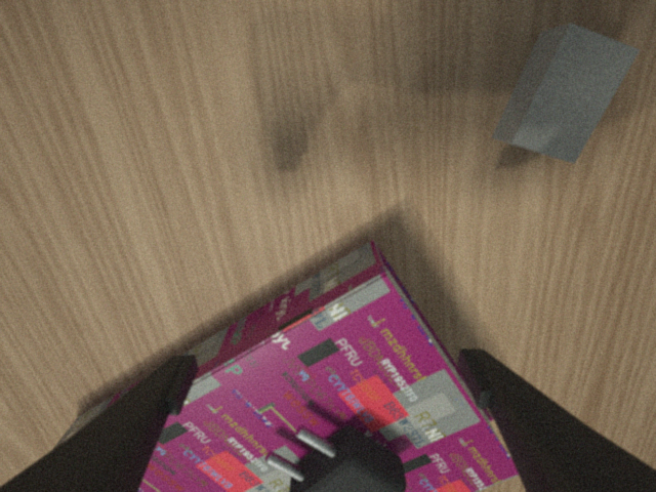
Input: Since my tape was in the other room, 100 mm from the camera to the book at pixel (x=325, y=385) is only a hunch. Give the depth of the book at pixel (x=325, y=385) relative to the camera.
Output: 132 mm.
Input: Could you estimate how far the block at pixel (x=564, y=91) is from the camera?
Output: 105 mm.
